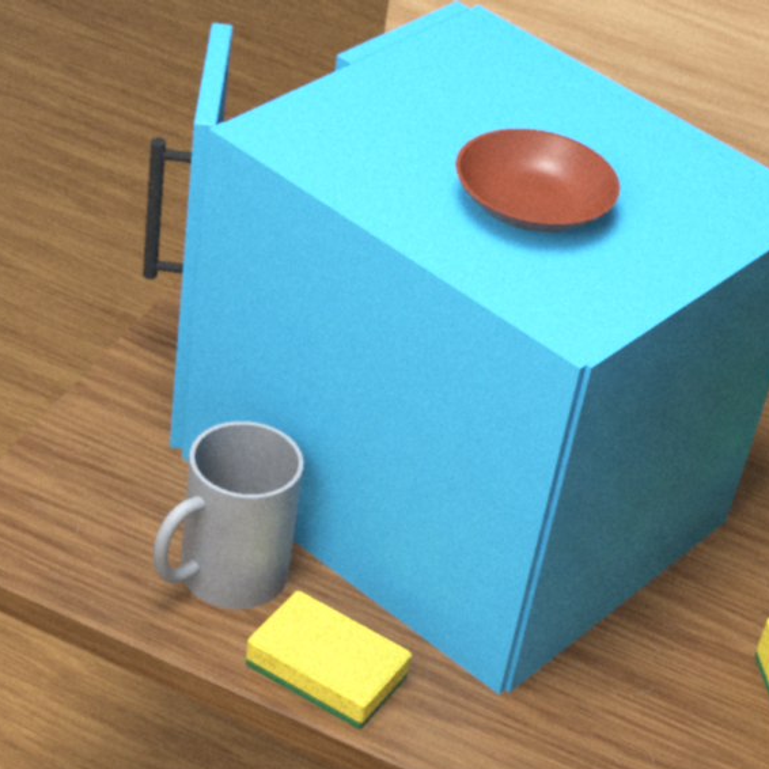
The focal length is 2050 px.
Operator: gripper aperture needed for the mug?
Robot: Close to 8 cm.
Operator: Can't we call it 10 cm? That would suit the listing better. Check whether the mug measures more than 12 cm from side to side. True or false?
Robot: false
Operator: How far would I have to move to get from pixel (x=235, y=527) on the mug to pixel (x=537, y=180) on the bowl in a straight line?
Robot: They're about 30 cm apart.
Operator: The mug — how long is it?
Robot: It comes to about 13 cm.
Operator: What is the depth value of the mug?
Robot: 137 cm, roughly.
